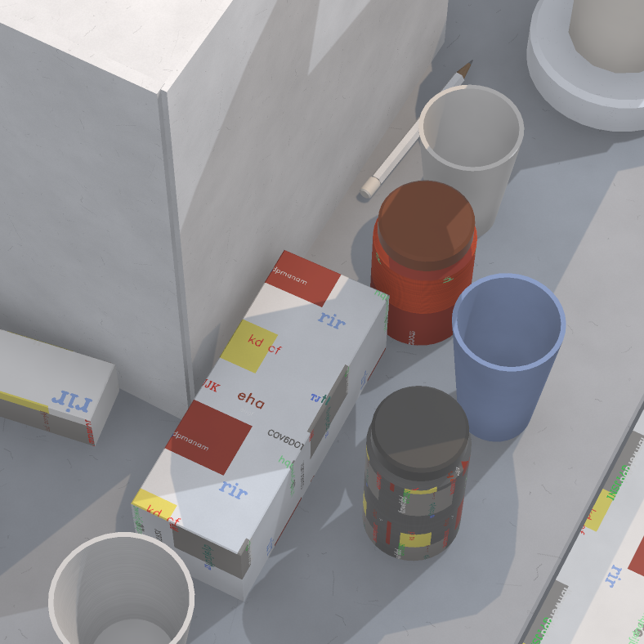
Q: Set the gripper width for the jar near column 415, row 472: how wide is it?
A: 0.06 m.
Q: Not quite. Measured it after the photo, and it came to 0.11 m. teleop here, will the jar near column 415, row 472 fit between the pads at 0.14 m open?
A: Yes.
